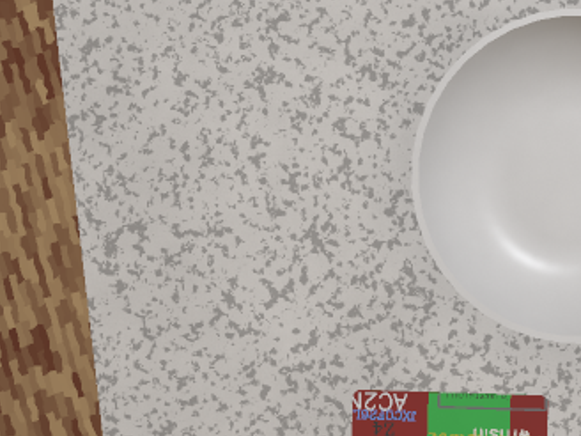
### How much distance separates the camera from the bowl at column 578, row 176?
~44cm.

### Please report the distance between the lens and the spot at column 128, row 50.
~48cm.

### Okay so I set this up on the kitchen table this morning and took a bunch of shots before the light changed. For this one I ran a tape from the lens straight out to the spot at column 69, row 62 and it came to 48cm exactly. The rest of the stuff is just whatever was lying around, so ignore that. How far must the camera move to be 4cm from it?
44cm.

